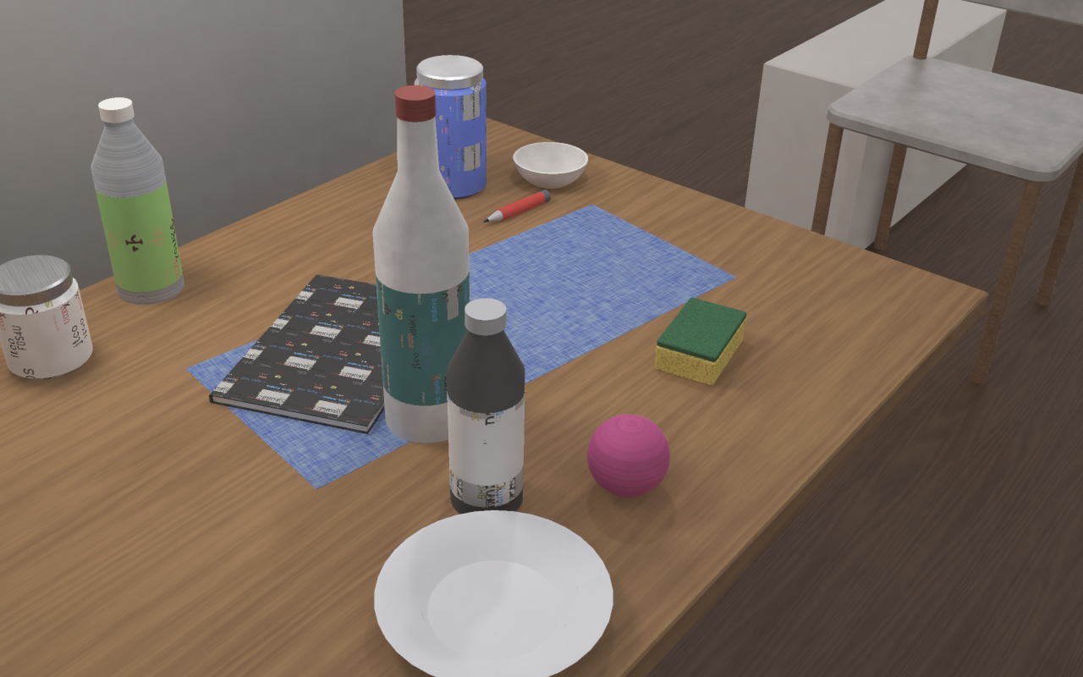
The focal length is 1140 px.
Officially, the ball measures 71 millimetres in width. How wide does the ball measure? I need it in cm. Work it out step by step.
Real size = 7.1 cm, as given
Answer: 7.1 cm
